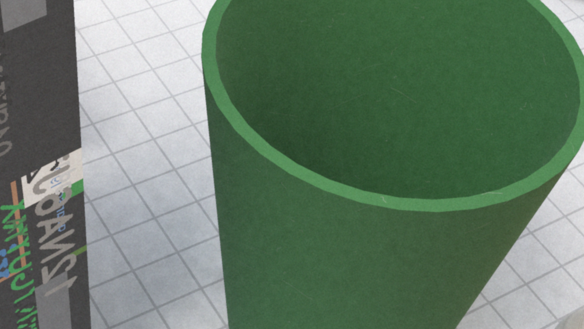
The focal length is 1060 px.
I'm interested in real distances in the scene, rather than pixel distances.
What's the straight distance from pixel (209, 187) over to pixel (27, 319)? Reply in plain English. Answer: As the crow flies, pixel (209, 187) to pixel (27, 319) is 4.2 inches.
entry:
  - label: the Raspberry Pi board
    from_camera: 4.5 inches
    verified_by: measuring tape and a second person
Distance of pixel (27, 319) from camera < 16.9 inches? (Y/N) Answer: Y
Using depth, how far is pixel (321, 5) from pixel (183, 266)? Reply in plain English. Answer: Straight-line distance, pixel (321, 5) to pixel (183, 266): 3.7 inches.
